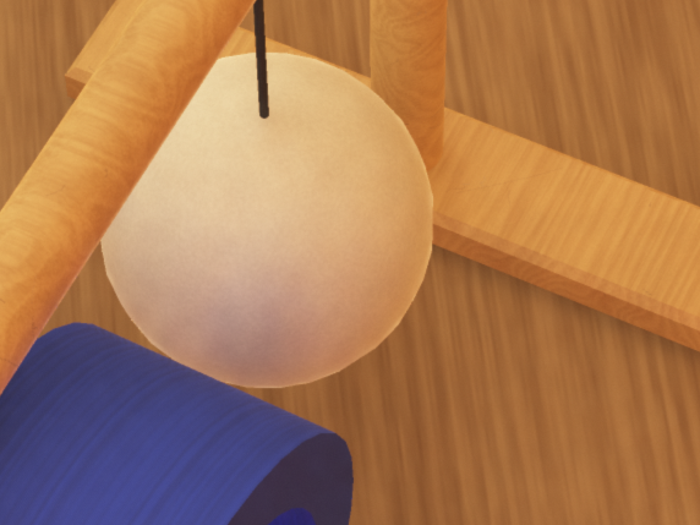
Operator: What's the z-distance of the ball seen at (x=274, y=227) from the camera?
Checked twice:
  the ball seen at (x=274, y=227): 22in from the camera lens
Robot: 22in
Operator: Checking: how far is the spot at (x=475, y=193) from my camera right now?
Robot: 25.9in
